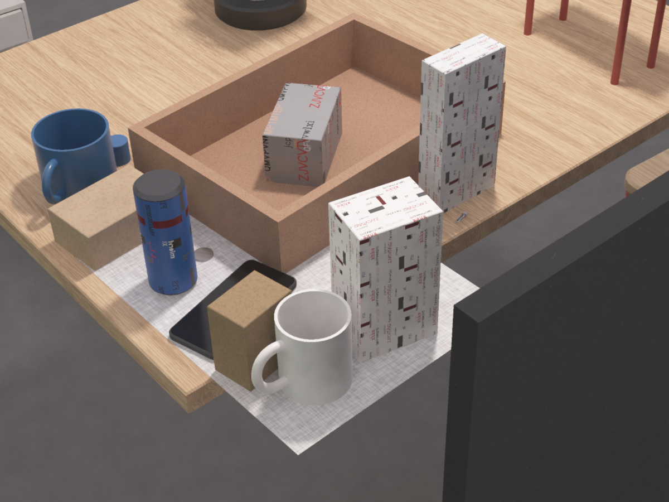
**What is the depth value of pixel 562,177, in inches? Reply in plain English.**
54.3 inches, roughly.

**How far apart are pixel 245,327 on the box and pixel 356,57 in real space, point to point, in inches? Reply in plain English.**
That's roughly 24.2 inches.

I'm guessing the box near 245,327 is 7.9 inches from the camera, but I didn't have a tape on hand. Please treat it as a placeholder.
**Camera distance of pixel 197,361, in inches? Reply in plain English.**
Estimated at 45.2 inches.

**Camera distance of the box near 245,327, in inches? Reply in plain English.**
It's 41.7 inches away.

